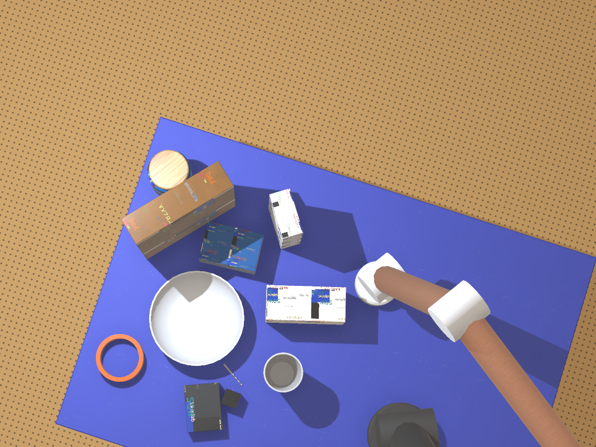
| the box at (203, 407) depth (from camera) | 2.69 meters |
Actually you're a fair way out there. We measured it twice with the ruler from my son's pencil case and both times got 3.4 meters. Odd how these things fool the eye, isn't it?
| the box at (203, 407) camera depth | 3.4 meters |
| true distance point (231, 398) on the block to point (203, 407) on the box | 0.07 meters |
